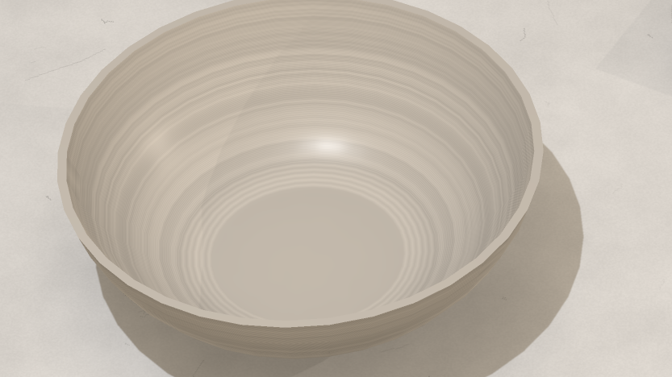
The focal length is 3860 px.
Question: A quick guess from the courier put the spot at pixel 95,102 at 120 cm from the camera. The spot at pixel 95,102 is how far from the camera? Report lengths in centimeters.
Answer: 130 cm

